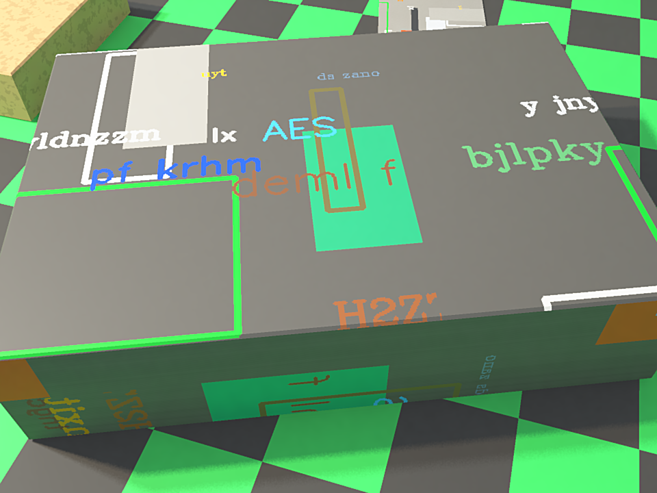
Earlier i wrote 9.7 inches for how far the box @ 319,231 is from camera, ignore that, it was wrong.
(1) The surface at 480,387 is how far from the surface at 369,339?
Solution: 1.9 inches
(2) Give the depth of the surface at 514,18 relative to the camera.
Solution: 13.6 inches
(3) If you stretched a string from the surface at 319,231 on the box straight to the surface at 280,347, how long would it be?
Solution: 1.4 inches
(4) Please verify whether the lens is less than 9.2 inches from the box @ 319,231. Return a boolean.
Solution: true
